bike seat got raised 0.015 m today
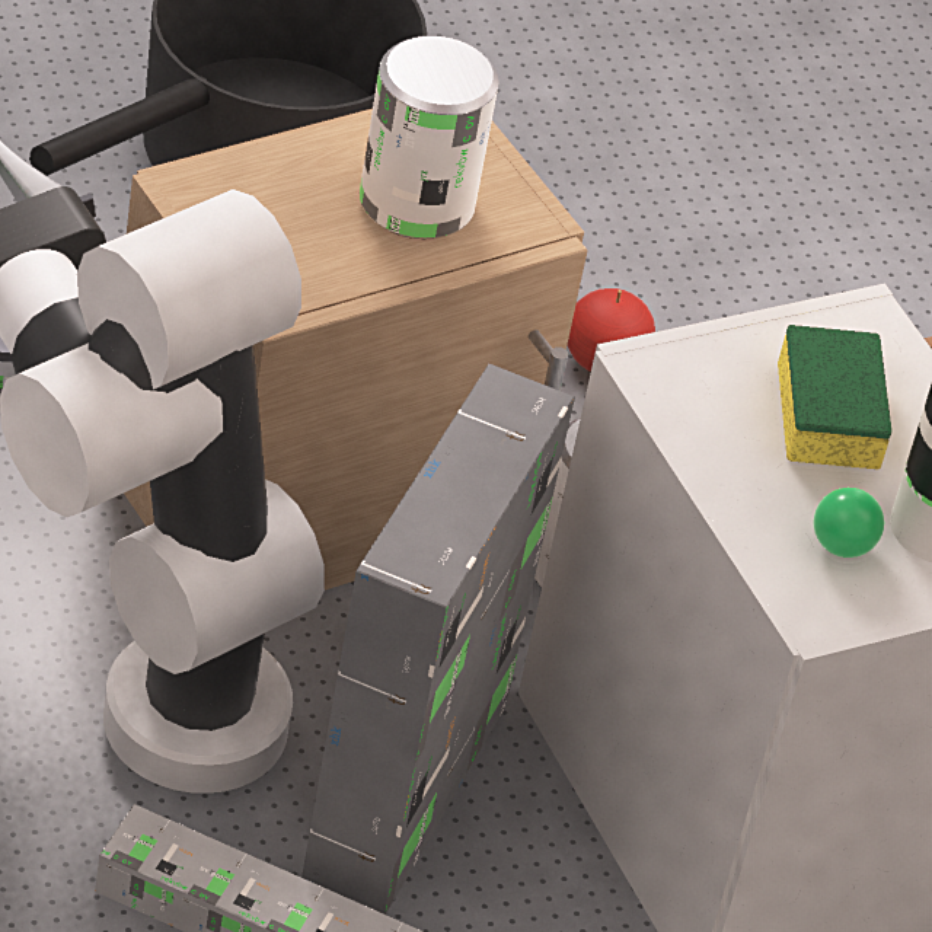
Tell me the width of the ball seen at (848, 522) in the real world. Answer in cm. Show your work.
Depth ≈ 222.2 cm
Edges: (814, 522), (883, 522)
Span in the image = 883 − 814 = 69 px
Focal length ≈ 3940 px
Actual span = depth × span in the image ÷ focal length = 222.2 × 69 ÷ 3940 = 3.9 cm
